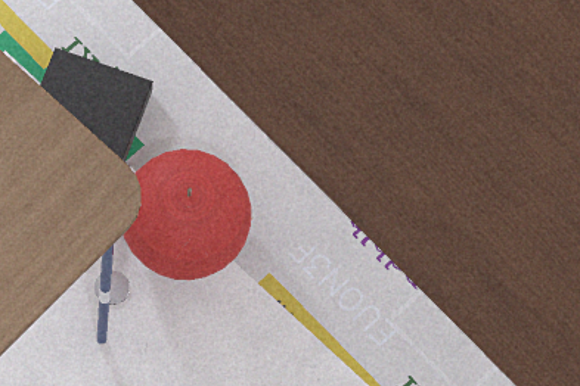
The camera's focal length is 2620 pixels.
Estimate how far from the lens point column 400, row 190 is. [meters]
Maybe 2.53 m.

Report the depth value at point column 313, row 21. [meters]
Looks like 2.58 m.

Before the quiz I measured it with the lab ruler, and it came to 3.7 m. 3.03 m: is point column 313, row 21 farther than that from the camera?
yes

